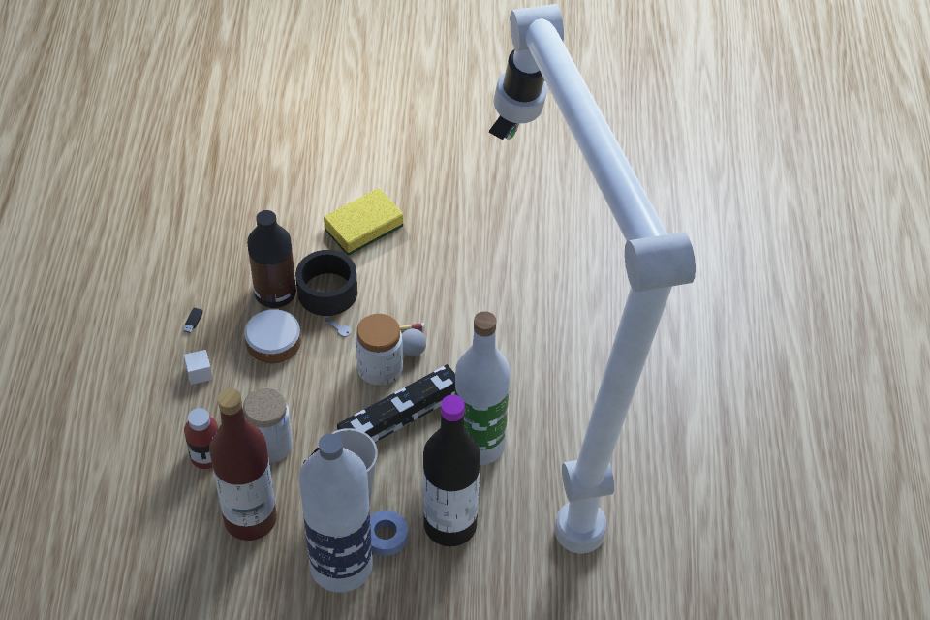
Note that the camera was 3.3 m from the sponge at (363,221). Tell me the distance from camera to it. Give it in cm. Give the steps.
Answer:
Depth ≈ 330.0 cm (from the question)
So the depth is 330.0 cm.
